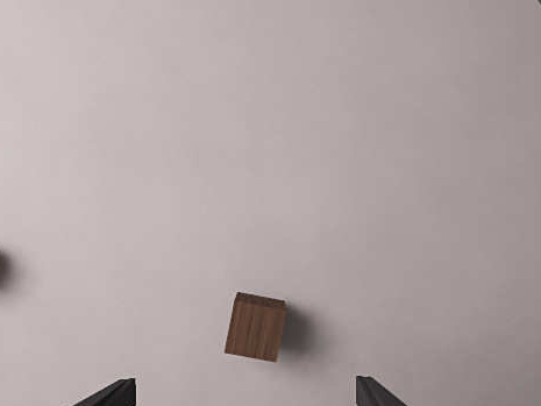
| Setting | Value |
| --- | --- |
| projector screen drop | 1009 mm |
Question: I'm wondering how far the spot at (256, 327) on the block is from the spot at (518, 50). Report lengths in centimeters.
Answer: Estimated: 18.2cm.

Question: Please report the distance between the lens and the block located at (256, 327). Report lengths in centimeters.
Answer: 22.1cm.

